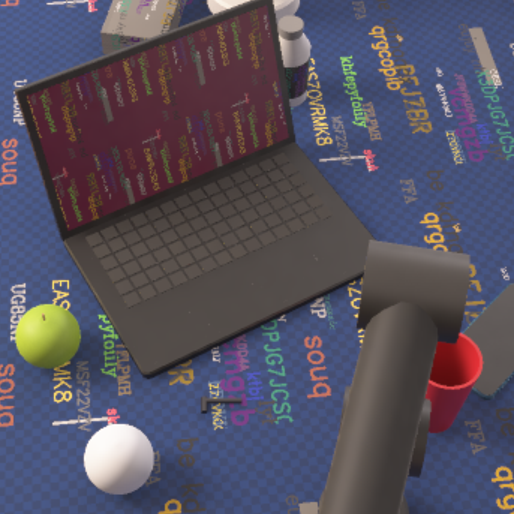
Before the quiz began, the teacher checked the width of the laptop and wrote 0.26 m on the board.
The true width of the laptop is 0.26 m.
